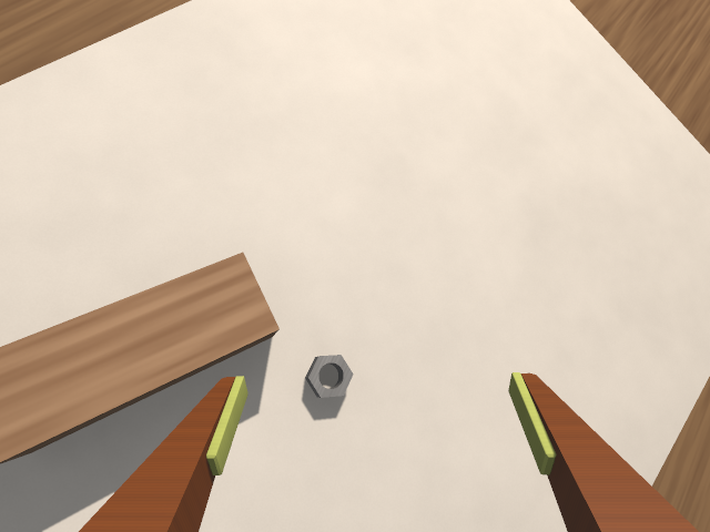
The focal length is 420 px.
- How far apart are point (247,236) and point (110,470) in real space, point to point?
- 11.9cm.
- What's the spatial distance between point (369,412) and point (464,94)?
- 21.4cm.
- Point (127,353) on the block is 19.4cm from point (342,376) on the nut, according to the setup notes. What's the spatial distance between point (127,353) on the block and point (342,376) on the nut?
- 19.4cm.
